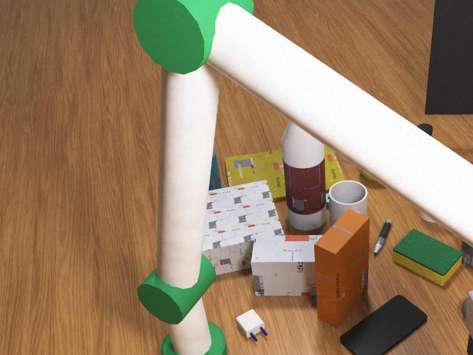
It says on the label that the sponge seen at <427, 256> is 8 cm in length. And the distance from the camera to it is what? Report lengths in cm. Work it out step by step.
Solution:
Real span = 8.0 cm (given)
Edge pixels: (399, 241), (455, 270)
Apparent span = sqrt((455 - 399)^2 + (270 - 241)^2) = 63 px
Focal length ≈ 630 px
Distance from the camera = focal length * real span / apparent span = 630 * 8.0 / 63 = 80.0 cm
